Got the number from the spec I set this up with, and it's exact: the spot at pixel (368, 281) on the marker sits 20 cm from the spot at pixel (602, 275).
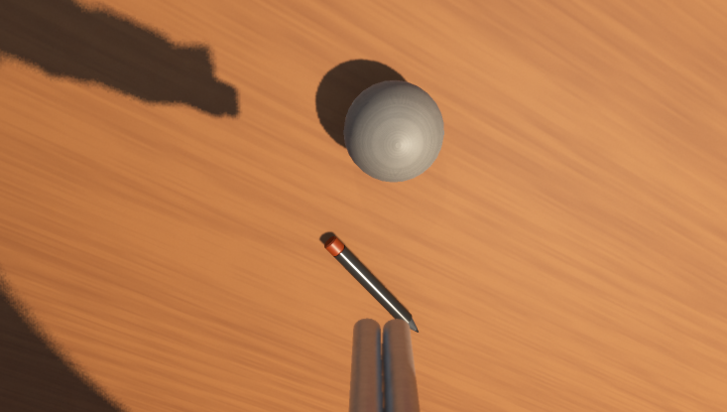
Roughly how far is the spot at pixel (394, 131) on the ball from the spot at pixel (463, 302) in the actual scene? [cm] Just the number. 19
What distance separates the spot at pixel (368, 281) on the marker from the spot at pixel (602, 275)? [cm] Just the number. 20
